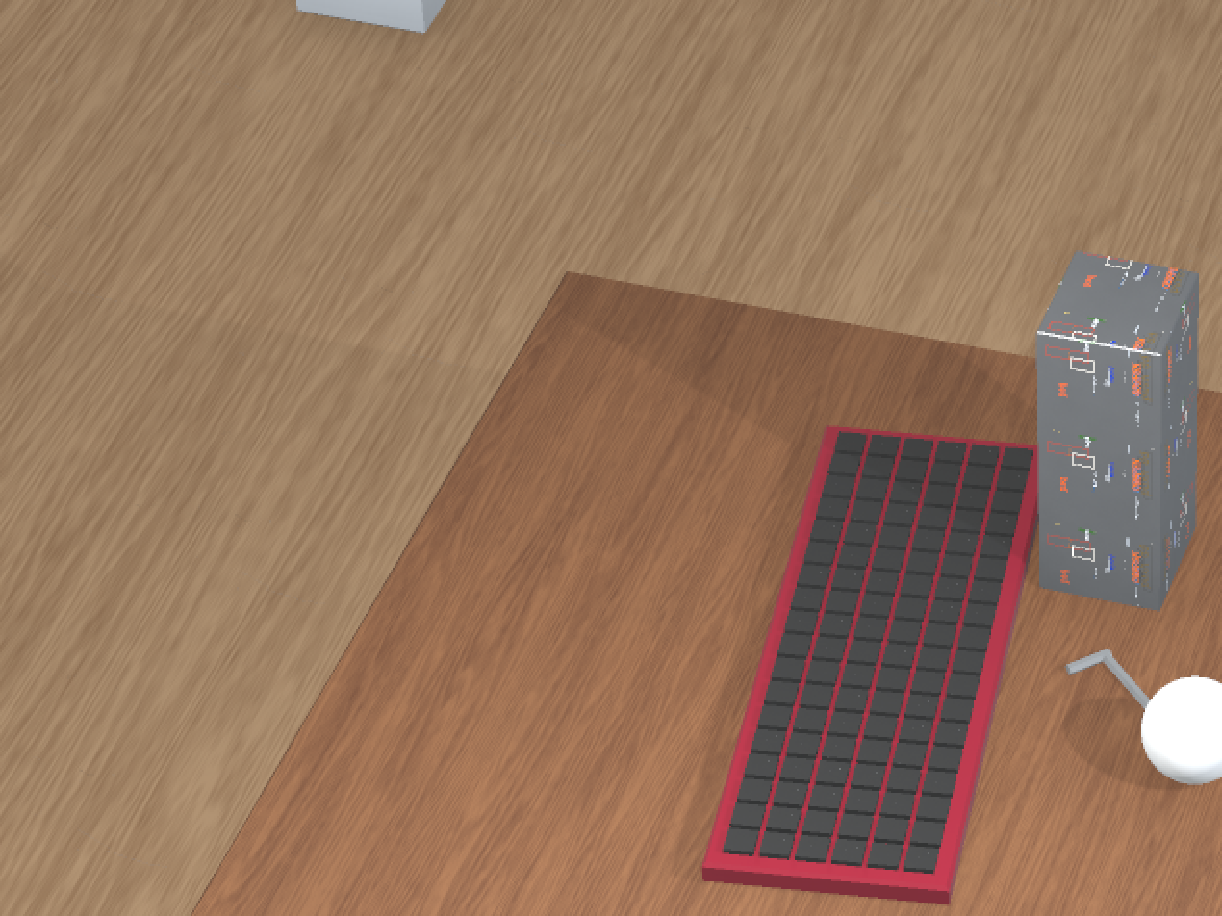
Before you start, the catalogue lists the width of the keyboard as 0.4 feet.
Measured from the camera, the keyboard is 9 feet away.
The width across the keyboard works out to 0.4 feet.
